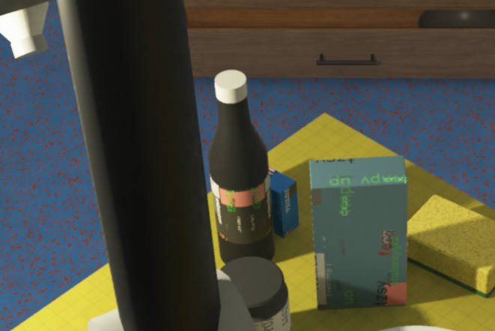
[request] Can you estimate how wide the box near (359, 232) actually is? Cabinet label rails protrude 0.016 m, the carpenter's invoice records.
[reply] 0.09 m.
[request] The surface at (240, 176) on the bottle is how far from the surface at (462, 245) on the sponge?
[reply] 0.24 m.
